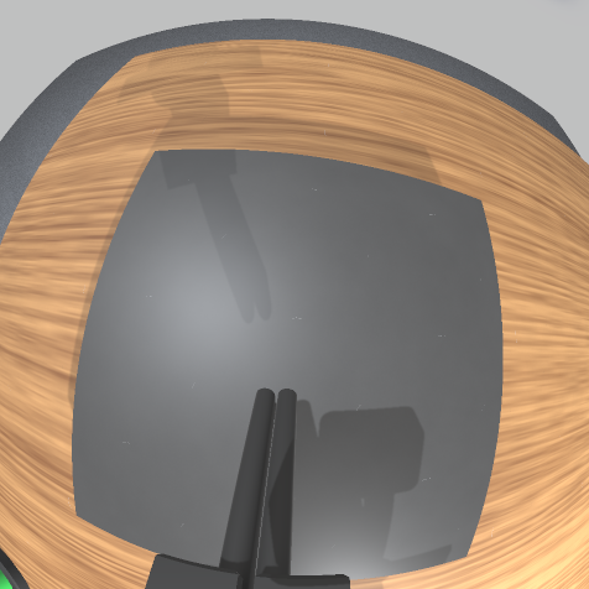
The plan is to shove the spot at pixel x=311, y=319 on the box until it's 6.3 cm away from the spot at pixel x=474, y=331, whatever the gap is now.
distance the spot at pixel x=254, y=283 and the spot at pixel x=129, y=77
43.3 cm.
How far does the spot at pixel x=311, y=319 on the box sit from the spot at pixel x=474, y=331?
9.2 cm.
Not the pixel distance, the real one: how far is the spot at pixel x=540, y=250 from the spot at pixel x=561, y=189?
19.4 cm.
